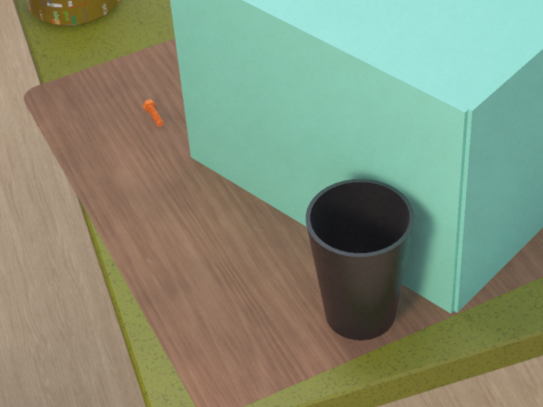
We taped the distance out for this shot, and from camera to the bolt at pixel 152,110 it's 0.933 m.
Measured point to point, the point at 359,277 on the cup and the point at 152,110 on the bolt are 0.262 m apart.
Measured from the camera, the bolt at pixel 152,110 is 0.933 m away.
